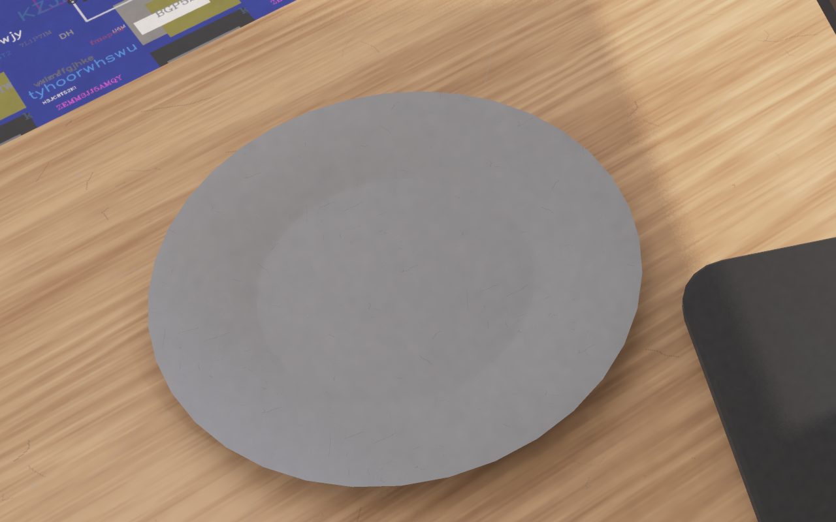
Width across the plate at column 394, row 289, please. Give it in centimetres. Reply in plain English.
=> Probably around 23.7 cm.
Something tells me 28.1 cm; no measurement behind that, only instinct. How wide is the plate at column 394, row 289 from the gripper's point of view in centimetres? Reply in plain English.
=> It's about 23.7 cm across.
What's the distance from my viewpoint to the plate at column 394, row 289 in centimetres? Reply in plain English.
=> The depth is 63.1 cm.
